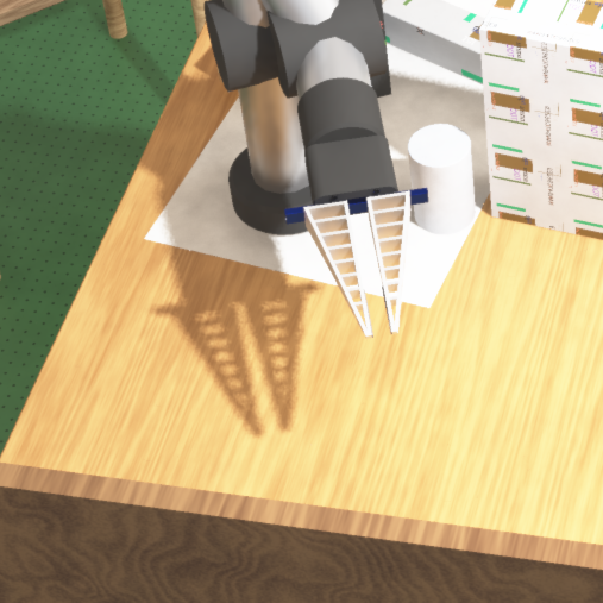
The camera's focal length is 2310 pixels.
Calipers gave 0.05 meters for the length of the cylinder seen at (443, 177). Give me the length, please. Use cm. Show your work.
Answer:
Actual size: about 5.0 cm (as stated)
Answer: 5.0 cm
